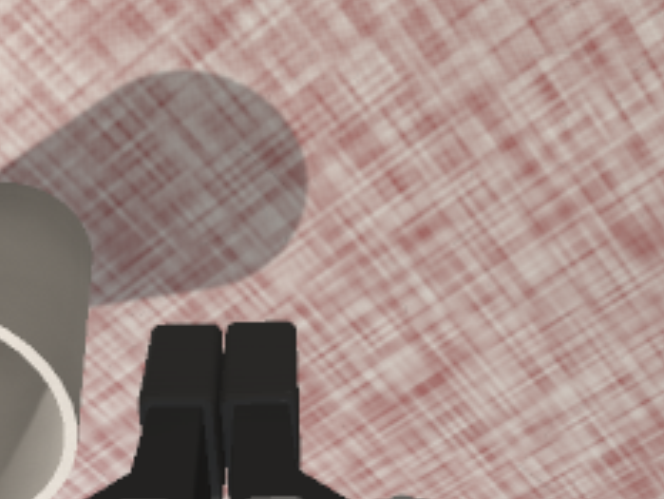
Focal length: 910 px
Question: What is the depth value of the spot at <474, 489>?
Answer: about 33.5 centimetres

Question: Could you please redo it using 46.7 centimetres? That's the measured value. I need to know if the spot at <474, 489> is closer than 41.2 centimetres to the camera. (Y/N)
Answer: N

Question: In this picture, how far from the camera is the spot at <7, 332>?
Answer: about 26.8 centimetres

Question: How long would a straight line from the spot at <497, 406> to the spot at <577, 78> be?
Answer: about 16.3 centimetres

